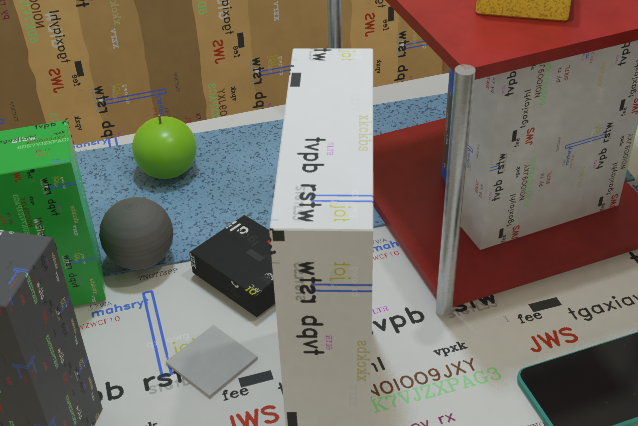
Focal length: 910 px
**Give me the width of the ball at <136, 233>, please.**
0.065 meters

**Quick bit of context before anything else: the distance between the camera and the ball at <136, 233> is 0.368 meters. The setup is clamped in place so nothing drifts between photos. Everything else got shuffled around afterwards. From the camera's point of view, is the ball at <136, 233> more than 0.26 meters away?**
yep

